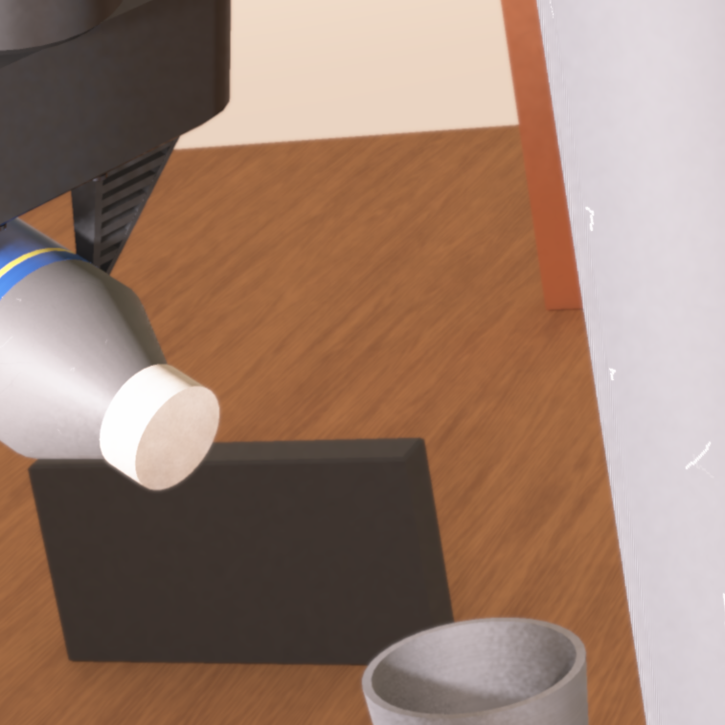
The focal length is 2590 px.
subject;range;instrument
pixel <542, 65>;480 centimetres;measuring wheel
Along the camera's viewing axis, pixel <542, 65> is 480 centimetres out.
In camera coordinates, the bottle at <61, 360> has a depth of 79.7 centimetres.
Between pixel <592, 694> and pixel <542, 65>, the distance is 172.3 centimetres.
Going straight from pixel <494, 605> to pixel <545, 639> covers 269.5 centimetres.
